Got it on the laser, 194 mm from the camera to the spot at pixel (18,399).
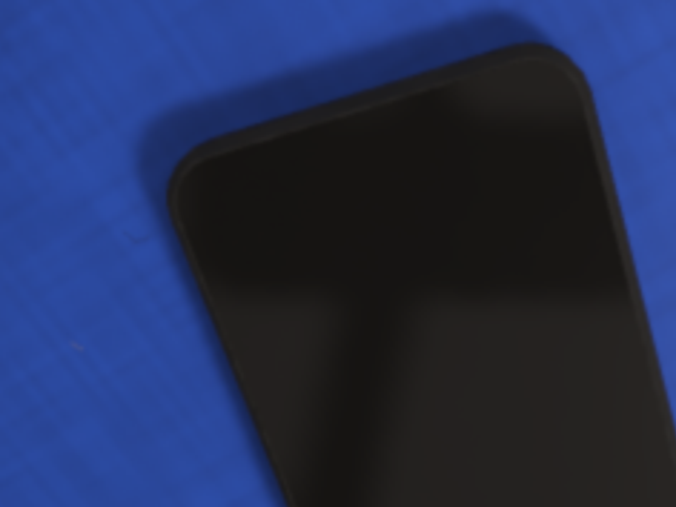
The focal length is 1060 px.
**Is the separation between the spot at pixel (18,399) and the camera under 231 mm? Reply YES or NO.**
YES

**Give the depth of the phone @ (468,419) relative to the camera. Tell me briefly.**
Relative to the camera, the phone @ (468,419) sits at a depth of 179 mm.

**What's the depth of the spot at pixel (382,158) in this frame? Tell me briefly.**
The distance from the camera to the spot at pixel (382,158) is 167 mm.

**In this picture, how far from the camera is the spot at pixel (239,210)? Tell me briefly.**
Seen from the camera, the spot at pixel (239,210) lies at a depth of 171 mm.

